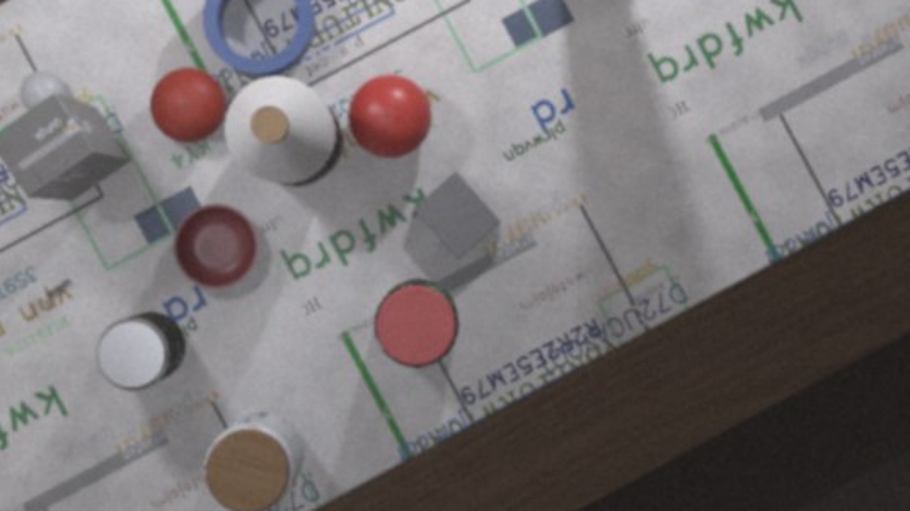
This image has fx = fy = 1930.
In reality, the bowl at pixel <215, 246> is 0.08 metres wide.
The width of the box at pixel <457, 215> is 0.06 metres.
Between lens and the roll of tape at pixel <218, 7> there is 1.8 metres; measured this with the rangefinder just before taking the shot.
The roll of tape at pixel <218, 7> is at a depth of 1.8 metres.
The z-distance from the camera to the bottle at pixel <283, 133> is 1.53 metres.
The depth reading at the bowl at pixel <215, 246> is 1.84 metres.
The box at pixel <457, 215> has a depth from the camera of 1.82 metres.
